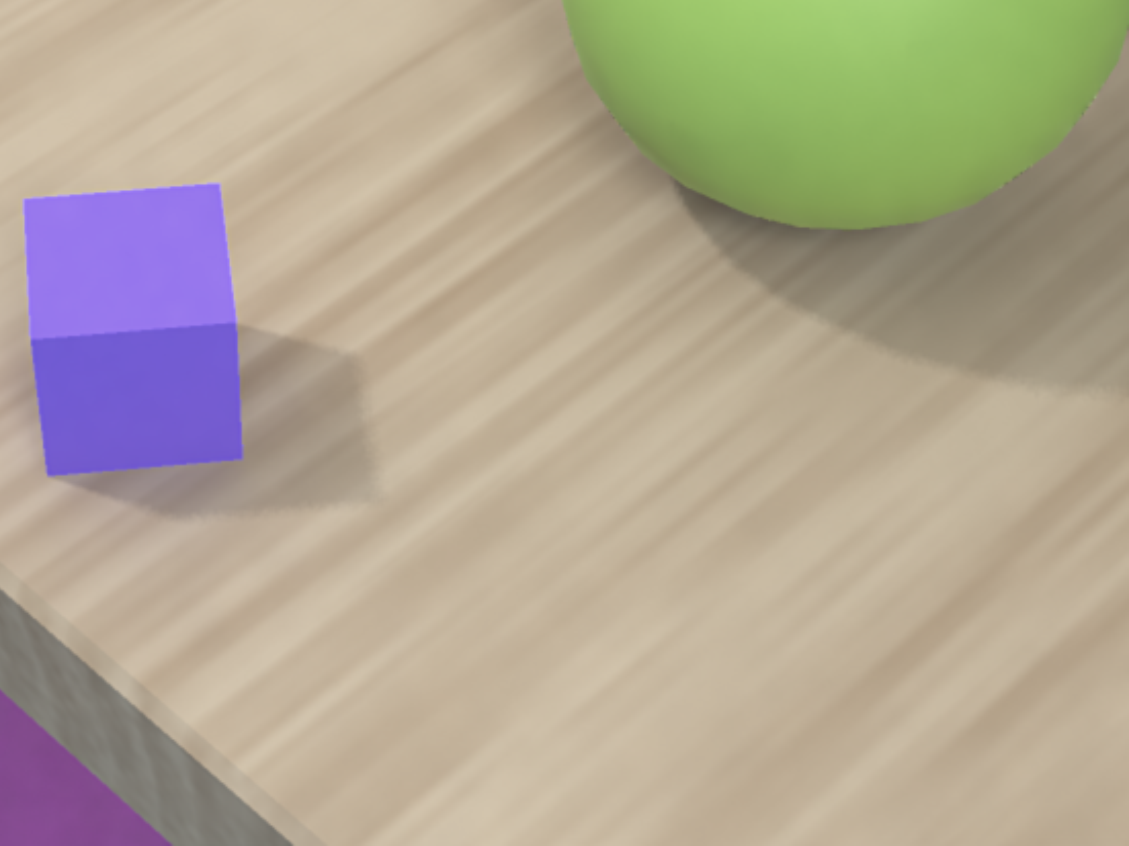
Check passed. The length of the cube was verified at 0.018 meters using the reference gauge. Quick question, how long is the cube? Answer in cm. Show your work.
Physical span = 1.8 cm (your figure)
So the length is 1.8 cm.
